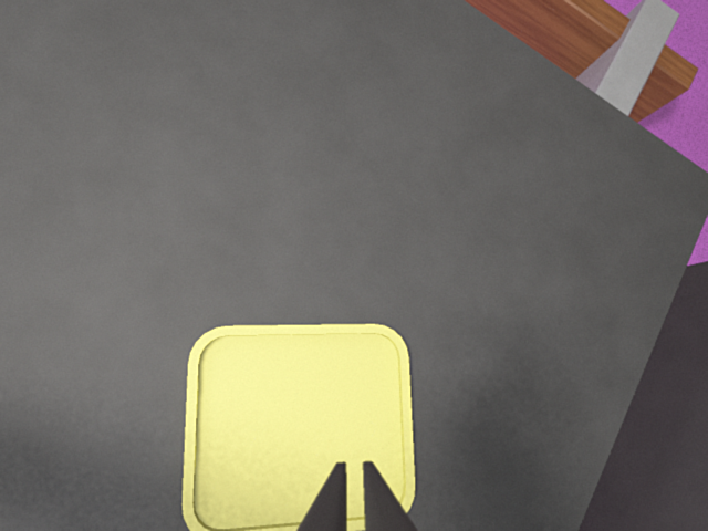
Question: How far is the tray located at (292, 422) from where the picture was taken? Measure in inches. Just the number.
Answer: 15.5

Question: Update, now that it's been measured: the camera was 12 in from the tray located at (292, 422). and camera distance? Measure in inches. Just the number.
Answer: 12

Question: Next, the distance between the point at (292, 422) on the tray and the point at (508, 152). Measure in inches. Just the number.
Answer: 10.5

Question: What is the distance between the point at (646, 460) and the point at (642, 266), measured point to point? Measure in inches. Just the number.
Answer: 7.7

